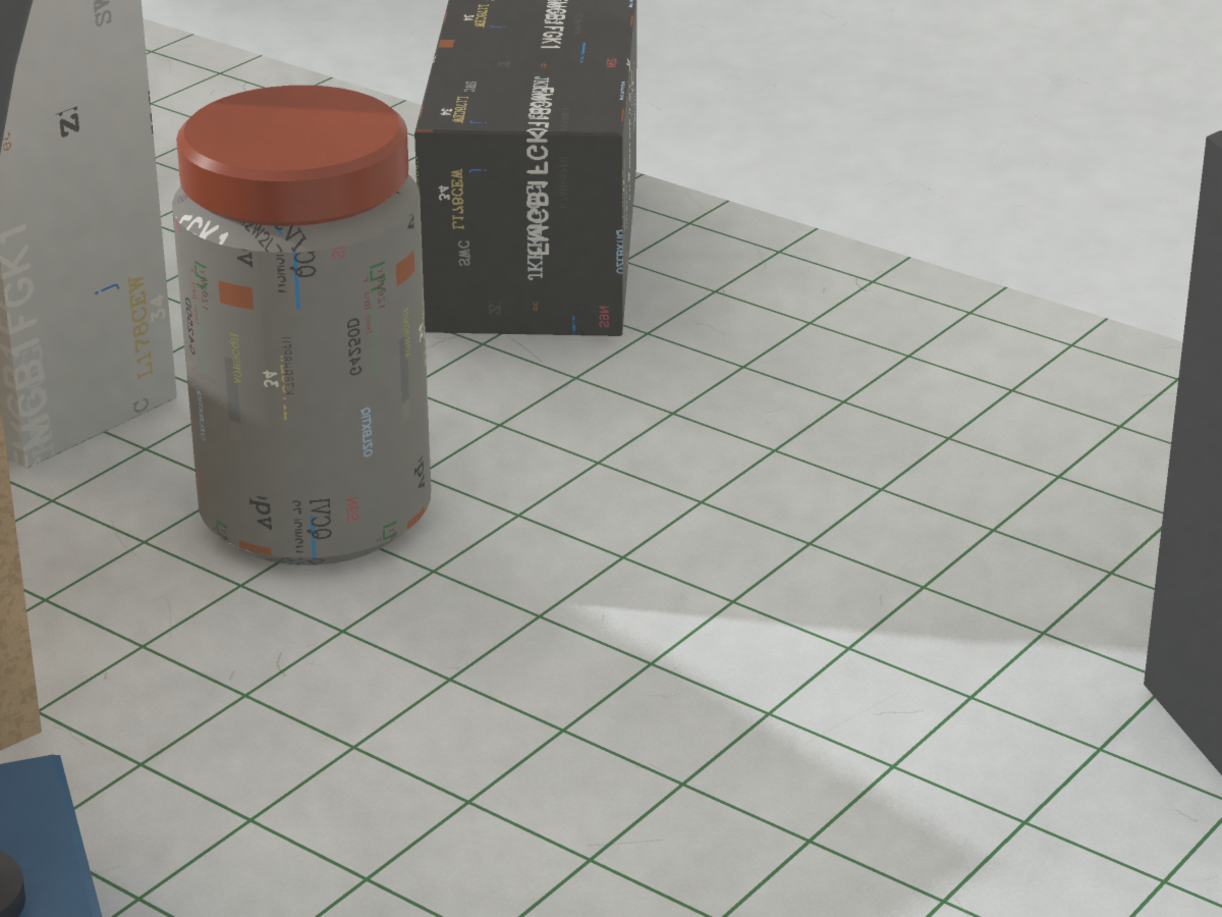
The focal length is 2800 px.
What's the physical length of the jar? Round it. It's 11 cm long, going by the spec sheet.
11 cm
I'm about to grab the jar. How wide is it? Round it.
5 cm
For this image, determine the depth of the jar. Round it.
62 cm
